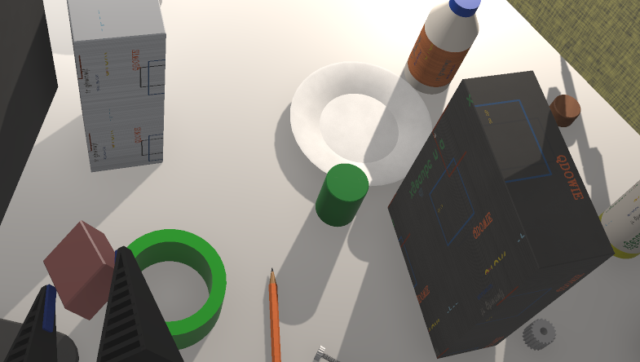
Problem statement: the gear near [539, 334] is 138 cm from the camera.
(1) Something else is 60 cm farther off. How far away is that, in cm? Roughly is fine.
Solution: 198 cm.
